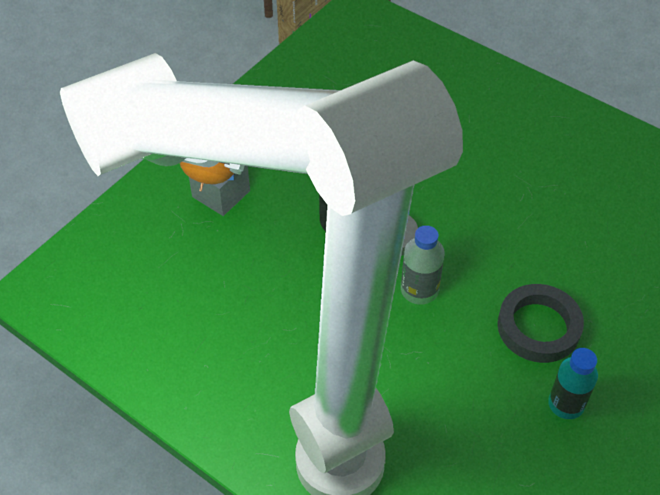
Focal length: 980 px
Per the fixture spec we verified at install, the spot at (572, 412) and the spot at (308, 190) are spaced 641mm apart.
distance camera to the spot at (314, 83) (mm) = 2037
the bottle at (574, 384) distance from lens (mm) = 1489
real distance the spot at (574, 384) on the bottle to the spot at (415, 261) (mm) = 321
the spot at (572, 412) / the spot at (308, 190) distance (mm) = 641
